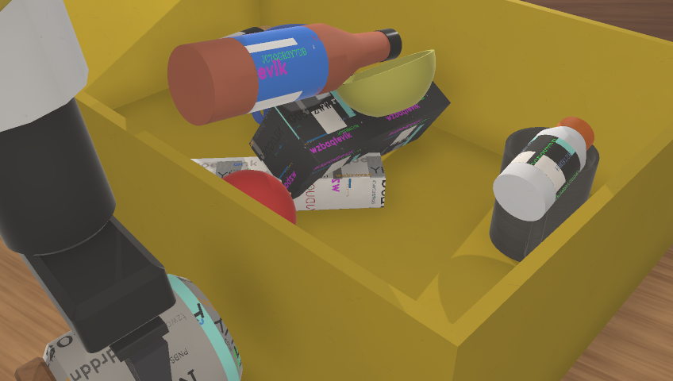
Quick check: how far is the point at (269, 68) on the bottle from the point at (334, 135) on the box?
around 11.6 centimetres
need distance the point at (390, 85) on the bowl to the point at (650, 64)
around 22.5 centimetres
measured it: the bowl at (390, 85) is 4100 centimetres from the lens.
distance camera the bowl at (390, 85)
It looks closer to 55.3 centimetres, so I'd double-check that 4100 centimetres.
